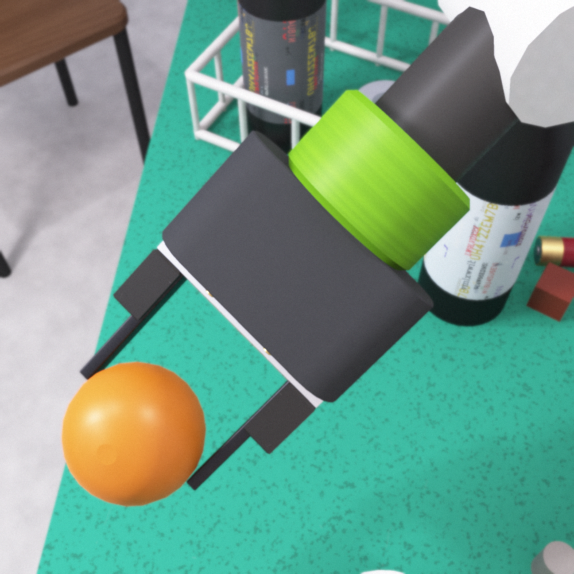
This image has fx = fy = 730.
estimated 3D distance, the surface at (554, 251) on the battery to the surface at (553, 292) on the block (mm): 48
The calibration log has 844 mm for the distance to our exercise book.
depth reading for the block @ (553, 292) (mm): 584
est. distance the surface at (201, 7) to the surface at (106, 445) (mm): 682
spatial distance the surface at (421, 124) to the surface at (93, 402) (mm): 175
